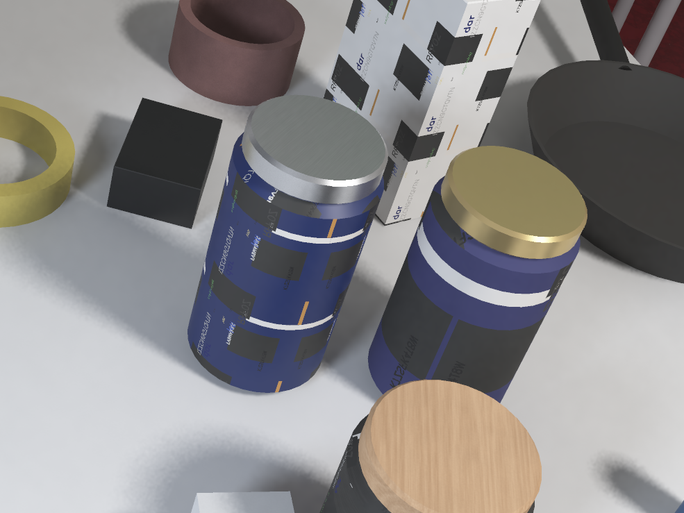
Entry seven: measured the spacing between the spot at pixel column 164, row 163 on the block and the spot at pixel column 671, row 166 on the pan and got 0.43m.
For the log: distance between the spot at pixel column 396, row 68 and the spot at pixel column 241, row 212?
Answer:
About 0.211m
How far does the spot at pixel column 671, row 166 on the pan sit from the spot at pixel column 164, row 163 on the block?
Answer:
0.43m
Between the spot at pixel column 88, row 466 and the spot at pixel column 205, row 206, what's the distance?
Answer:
About 0.223m
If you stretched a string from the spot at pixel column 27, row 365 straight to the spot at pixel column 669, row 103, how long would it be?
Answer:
About 0.588m
